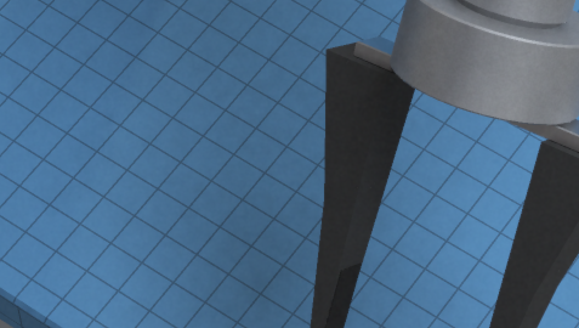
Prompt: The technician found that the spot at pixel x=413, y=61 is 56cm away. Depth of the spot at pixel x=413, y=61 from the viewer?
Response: 56cm

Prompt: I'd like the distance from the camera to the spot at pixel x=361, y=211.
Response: about 59.9cm

